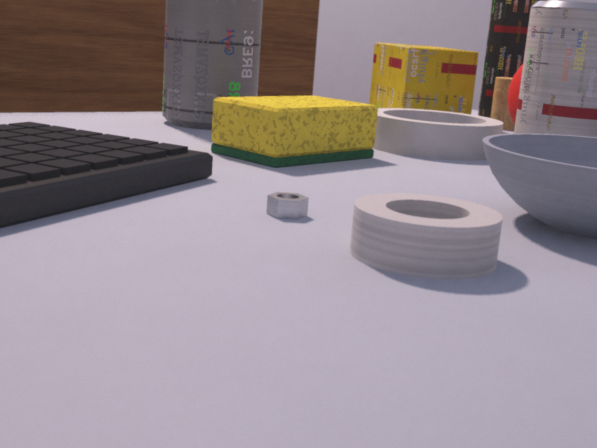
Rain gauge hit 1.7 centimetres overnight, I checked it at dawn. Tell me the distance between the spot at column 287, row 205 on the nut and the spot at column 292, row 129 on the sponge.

approx. 13.4 centimetres

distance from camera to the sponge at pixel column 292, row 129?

approx. 48.6 centimetres

